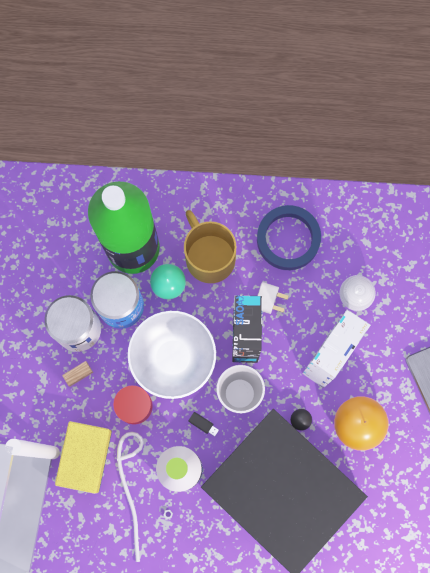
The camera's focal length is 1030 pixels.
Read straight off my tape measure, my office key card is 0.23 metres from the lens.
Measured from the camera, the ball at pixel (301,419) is 1.59 metres away.
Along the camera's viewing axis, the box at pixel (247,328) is 1.48 metres out.
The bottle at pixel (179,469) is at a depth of 1.41 metres.
